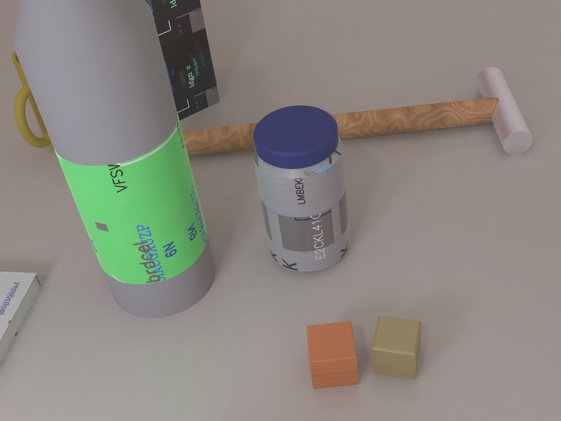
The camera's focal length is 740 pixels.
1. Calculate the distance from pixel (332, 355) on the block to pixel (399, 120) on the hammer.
11.4 in
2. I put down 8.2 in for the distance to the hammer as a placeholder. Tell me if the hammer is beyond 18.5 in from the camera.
Yes
